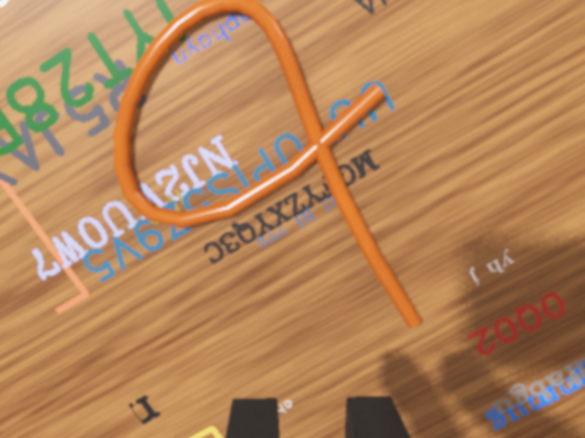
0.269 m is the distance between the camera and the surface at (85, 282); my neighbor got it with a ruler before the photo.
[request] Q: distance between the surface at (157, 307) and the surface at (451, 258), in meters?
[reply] 0.131 m
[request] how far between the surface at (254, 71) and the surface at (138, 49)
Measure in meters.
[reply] 0.046 m
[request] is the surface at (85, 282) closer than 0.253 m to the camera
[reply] no
